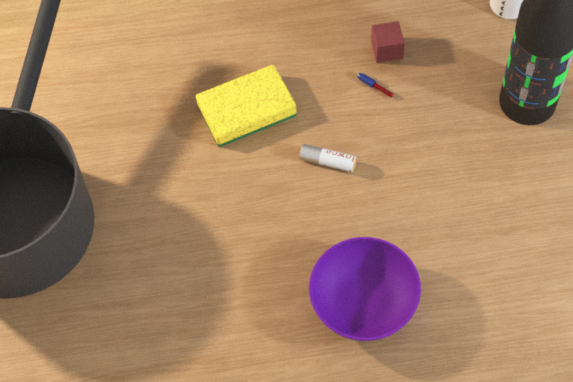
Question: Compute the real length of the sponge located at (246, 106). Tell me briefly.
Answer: Maybe 0.11 m.

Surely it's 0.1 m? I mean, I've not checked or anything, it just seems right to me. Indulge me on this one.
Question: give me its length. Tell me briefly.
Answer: 0.11 m, roughly.

